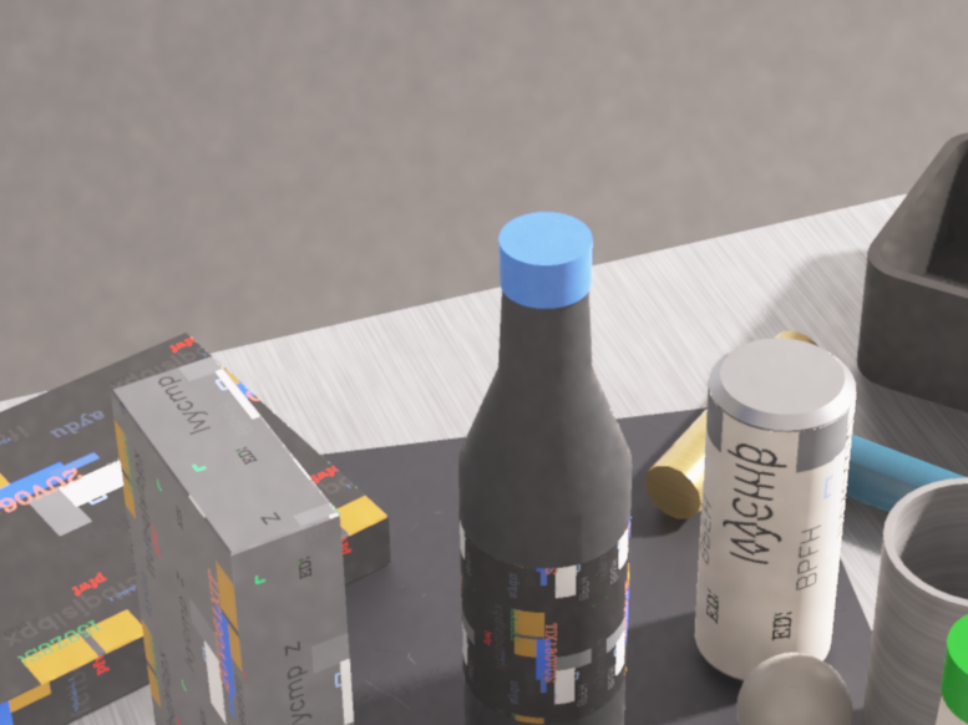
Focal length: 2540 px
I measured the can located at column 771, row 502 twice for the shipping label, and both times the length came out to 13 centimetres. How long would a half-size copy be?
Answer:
That comes to 6.5 centimetres.
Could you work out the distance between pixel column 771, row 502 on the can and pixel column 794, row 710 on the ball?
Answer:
7.8 centimetres
